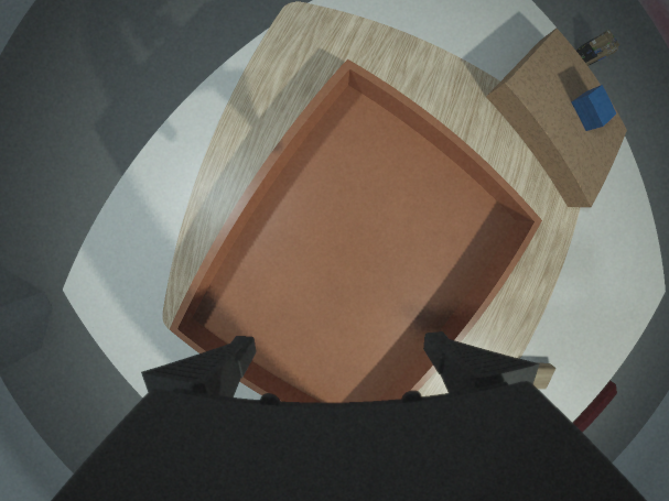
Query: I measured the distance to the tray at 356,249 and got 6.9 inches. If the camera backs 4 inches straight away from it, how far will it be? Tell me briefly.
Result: That comes to 10.9 inches.
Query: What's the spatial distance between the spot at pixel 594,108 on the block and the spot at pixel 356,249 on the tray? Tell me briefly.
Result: 8.2 inches
